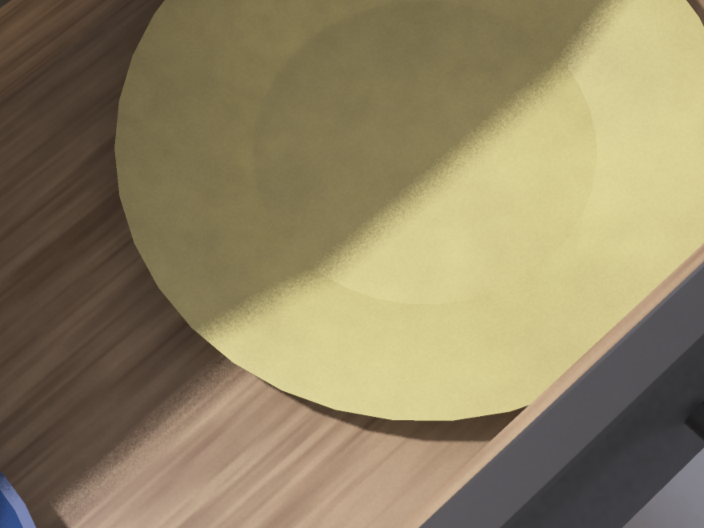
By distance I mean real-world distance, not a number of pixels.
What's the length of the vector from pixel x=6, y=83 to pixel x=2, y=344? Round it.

0.08 meters

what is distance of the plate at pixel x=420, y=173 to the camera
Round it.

0.5 meters

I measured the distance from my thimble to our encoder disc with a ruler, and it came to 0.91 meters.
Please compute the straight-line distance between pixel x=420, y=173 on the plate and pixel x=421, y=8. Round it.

0.06 meters

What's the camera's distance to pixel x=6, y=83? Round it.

0.52 meters

